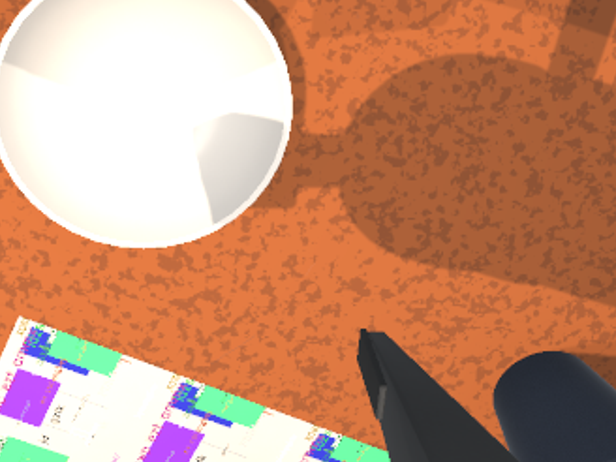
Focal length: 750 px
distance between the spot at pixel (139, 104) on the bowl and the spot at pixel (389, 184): 13 cm
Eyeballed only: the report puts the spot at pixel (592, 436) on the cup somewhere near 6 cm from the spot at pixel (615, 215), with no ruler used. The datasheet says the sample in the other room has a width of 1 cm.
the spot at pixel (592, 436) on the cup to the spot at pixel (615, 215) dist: 11 cm
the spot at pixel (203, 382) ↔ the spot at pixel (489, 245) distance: 17 cm
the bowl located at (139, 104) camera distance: 33 cm
